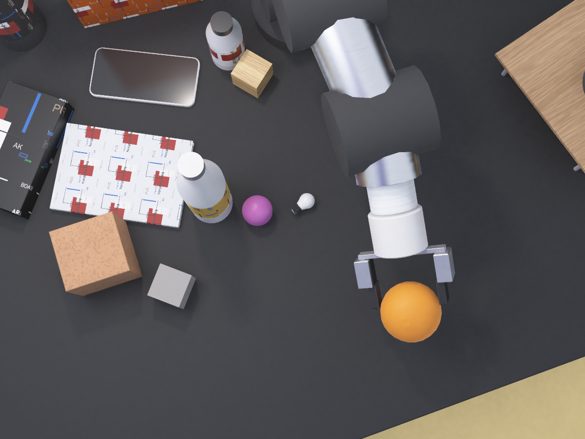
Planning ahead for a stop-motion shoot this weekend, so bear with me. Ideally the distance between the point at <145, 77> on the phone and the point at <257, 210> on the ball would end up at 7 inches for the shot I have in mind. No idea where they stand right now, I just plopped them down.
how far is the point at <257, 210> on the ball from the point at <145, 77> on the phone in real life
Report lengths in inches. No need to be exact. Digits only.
10
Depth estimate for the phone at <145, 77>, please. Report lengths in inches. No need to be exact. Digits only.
45
